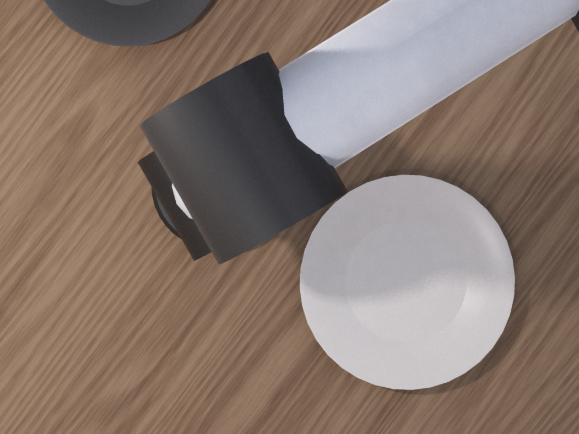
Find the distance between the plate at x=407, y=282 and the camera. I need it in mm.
1736
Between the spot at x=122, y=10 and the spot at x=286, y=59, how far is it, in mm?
164
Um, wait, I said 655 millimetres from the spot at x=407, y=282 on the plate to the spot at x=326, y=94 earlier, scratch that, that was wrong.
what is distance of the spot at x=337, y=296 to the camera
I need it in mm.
1731
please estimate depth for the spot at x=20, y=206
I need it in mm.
1729
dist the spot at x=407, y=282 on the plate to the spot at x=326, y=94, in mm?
675
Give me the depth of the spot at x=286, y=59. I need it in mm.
1734
